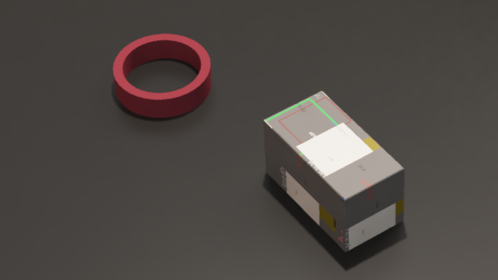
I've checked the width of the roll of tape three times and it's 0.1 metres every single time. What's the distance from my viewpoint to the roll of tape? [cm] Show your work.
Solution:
Actual size ≈ 10.0 cm (your figure)
Endpoints: (114, 76), (210, 76)
Apparent size = 210 - 114 = 96 px
Focal length ≈ 2000 px
Distance from the camera = focal length * actual size / apparent size = 2000 * 10.0 / 96 = 208.3 cm
